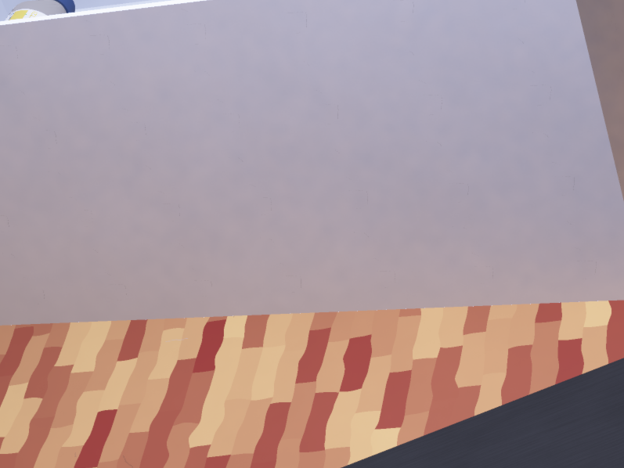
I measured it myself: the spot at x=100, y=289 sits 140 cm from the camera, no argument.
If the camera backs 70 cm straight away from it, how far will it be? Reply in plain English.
That would be 210 cm.
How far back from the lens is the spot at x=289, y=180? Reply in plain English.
The camera is separated from the spot at x=289, y=180 by 127.4 cm.
